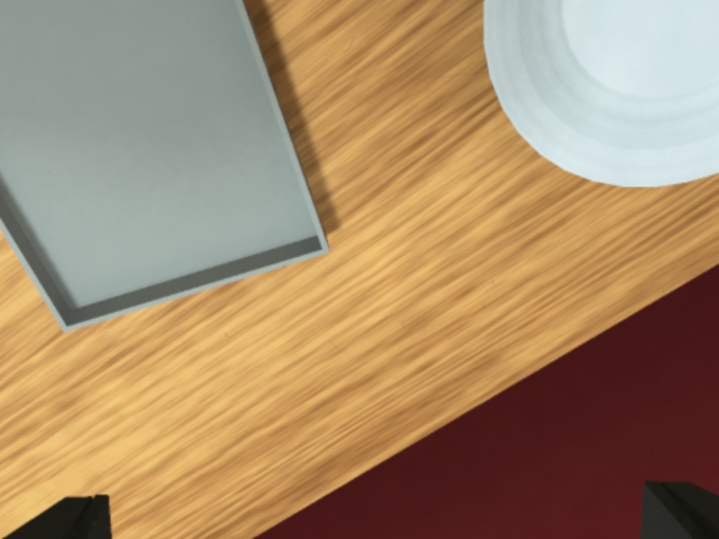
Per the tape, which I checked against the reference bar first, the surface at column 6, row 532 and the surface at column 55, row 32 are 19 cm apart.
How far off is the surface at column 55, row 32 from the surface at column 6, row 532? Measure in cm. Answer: 19
